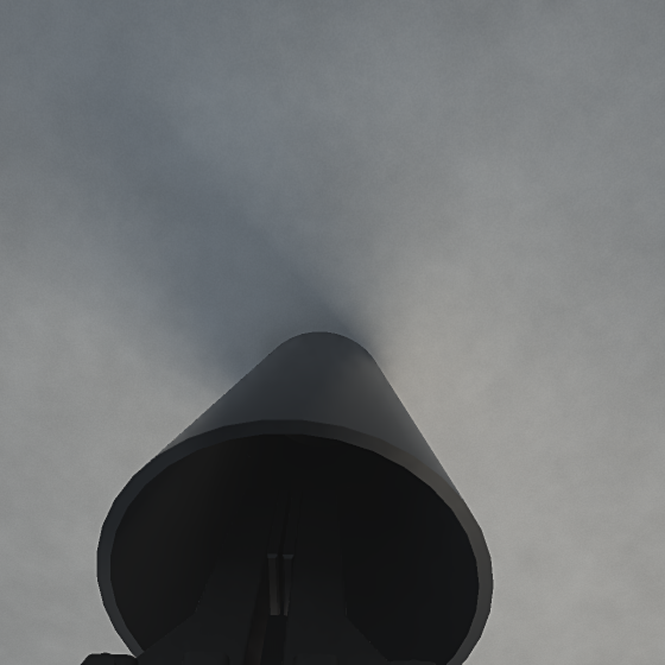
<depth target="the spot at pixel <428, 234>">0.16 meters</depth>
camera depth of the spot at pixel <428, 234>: 0.16 meters
